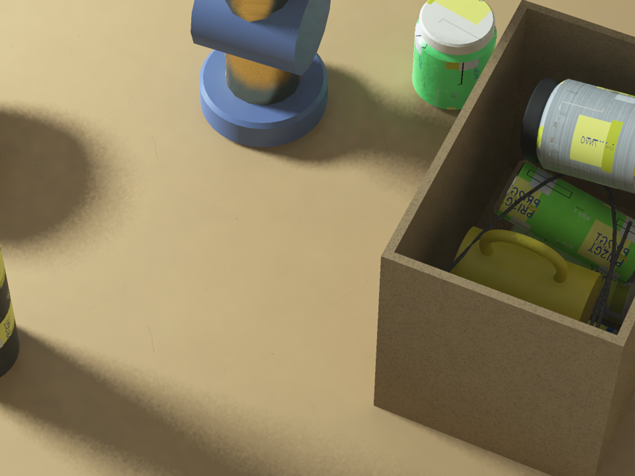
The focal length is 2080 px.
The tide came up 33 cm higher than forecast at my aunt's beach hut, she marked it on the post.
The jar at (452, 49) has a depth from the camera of 192 cm.
